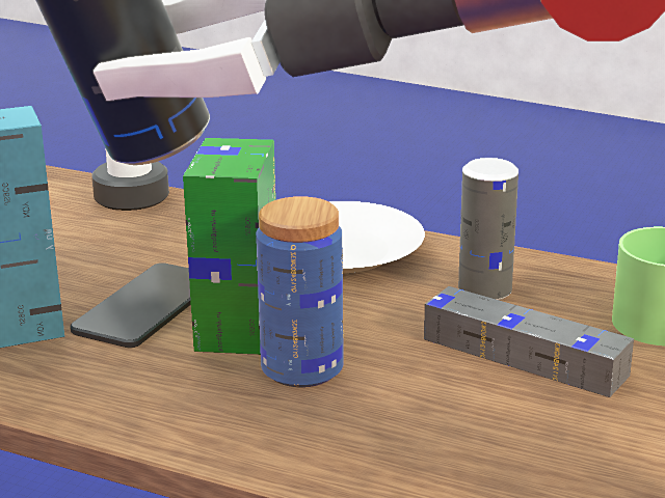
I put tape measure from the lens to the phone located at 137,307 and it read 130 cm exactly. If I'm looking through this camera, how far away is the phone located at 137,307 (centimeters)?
130cm
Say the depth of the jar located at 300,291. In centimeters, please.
112cm
